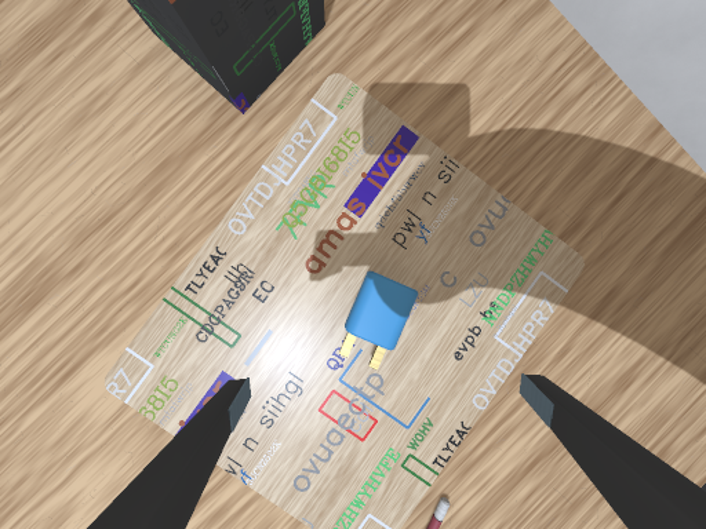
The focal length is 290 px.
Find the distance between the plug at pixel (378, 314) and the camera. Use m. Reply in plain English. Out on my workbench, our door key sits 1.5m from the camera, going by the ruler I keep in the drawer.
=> The depth of the plug at pixel (378, 314) is 0.185m.
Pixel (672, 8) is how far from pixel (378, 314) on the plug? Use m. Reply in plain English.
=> Measured in 3D, the distance from pixel (378, 314) on the plug to pixel (672, 8) is 0.527m.
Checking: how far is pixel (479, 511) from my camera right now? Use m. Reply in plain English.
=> Seen from the camera, pixel (479, 511) lies at a depth of 0.216m.
